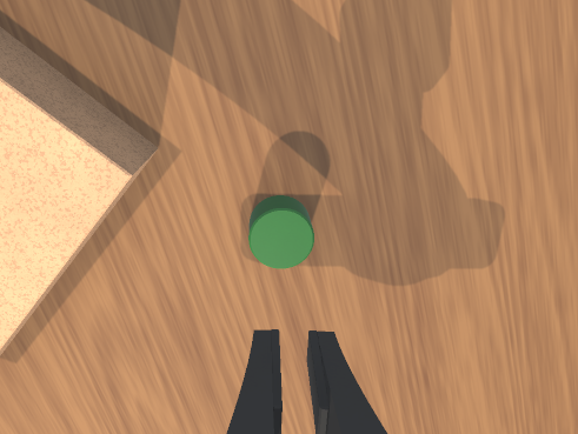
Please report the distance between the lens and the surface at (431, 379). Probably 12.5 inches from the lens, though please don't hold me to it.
11.5 inches
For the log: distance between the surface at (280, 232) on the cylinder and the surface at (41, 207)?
4.1 inches
